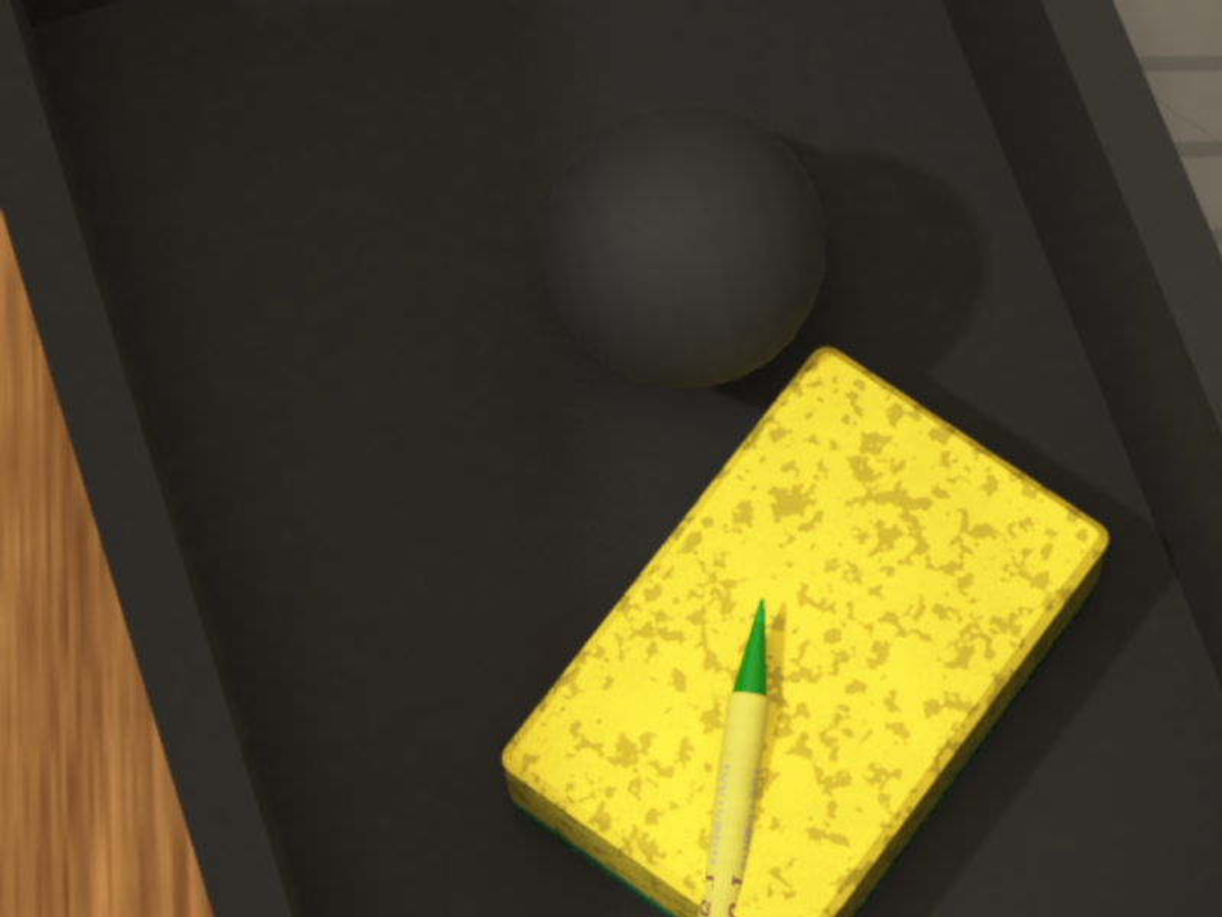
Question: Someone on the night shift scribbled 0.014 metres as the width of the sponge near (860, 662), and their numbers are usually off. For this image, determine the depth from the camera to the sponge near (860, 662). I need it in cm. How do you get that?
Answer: Physical span ≈ 6.9 cm
Opposite edges: (655, 556), (958, 778)
Span in the image = √((958 - 655)² + (778 - 556)²) = 376 px
Focal length ≈ 3660 px
Distance = focal length × physical span / span in the image = 3660 × 6.9 / 376 = 67.2 cm
